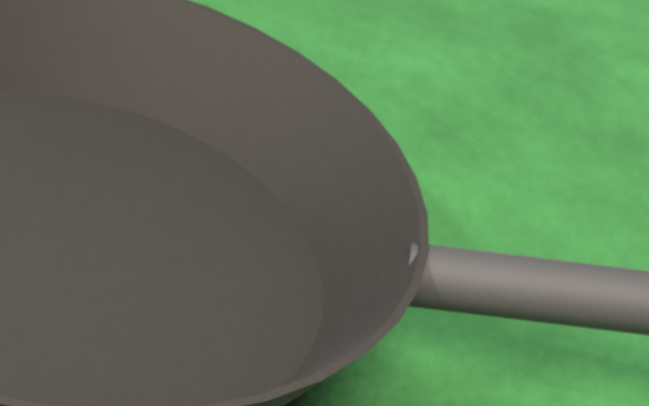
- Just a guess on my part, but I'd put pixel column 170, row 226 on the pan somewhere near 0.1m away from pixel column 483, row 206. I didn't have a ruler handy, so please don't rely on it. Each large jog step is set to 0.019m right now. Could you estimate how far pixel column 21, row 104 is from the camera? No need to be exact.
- 0.6m
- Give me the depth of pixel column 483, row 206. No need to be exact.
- 0.63m
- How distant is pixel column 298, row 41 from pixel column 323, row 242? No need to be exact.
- 0.16m
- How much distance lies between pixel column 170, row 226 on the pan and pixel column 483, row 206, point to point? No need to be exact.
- 0.14m
